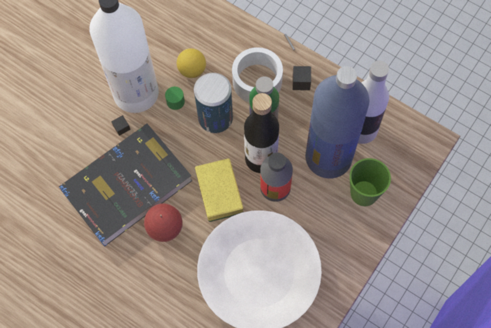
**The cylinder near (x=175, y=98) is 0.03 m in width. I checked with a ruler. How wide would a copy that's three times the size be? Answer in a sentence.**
It works out to 0.09 m.

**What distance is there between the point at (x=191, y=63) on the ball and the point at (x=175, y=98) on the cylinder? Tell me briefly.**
0.06 m

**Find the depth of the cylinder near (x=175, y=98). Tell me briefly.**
1.28 m from the camera.

